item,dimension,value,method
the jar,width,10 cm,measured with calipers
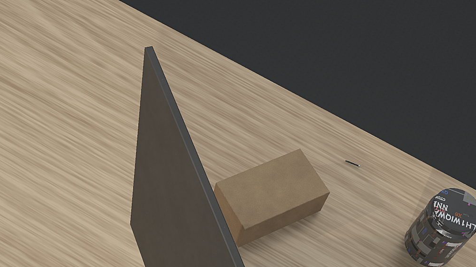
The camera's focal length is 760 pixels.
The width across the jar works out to 10 cm.
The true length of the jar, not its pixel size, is 17.5 cm.
